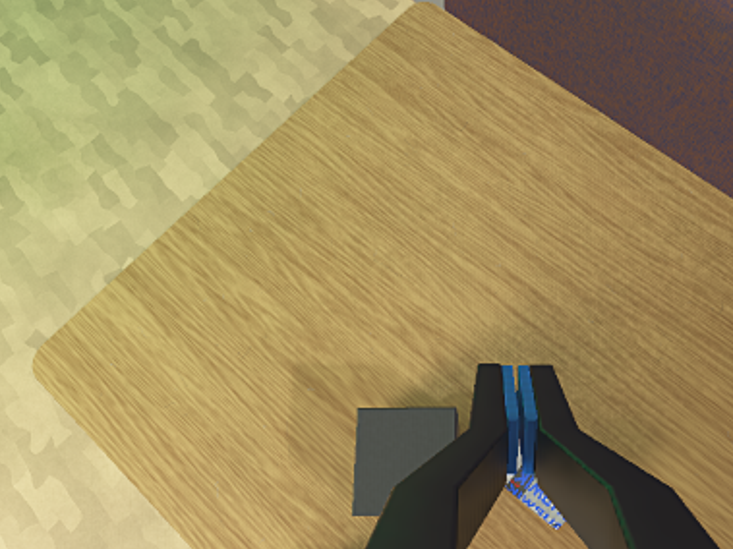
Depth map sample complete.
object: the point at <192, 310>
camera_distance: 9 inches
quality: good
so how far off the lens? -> 9 inches.
